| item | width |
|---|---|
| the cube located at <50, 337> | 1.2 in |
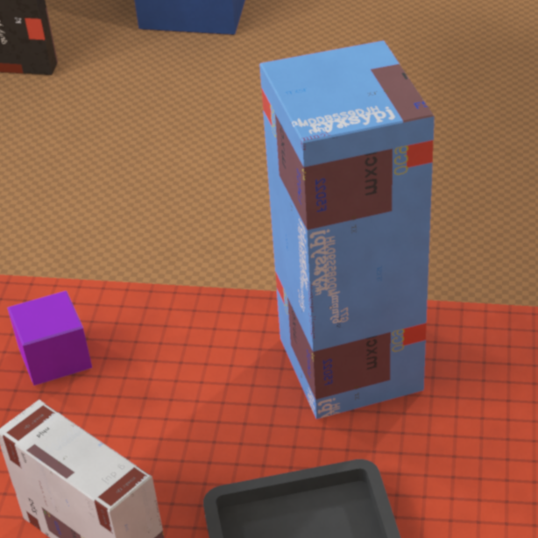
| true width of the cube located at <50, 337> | 1.2 in |
